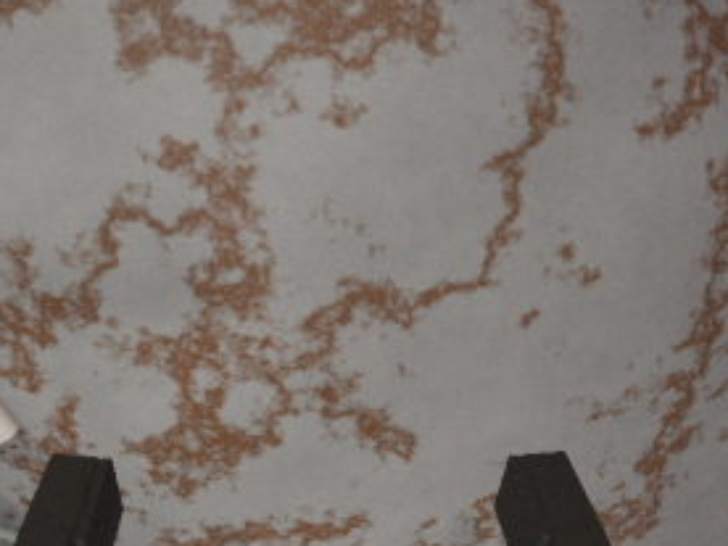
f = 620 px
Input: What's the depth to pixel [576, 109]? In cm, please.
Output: 16.9 cm
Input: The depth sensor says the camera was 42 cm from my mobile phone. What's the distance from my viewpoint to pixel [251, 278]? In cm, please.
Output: 17.8 cm
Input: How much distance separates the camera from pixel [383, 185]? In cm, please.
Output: 17.1 cm
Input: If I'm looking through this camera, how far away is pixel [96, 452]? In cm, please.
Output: 19.9 cm
